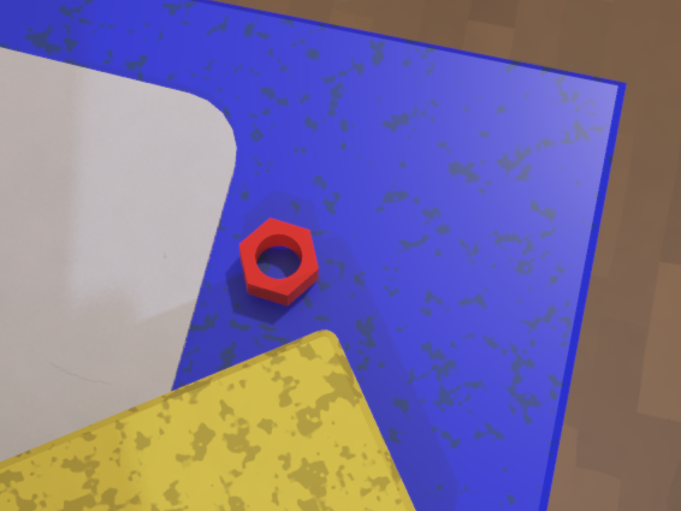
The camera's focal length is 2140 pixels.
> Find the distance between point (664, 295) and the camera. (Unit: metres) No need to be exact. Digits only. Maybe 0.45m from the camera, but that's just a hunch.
1.25
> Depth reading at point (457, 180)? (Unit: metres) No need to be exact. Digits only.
0.49
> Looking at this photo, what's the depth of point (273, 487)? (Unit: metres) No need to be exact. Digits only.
0.44
